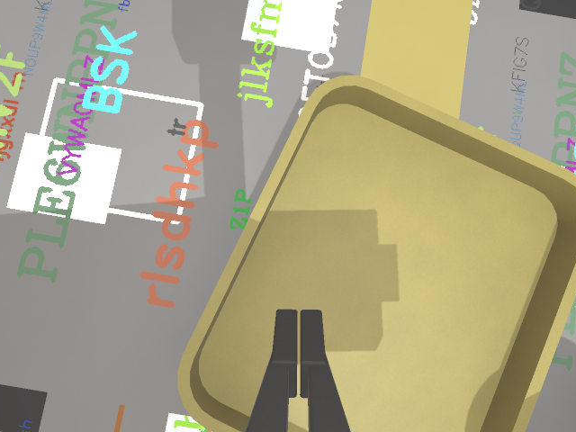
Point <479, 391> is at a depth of 191 millimetres.
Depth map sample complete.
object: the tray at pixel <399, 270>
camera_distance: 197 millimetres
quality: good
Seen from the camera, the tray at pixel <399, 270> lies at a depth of 197 millimetres.
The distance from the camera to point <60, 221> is 197 millimetres.
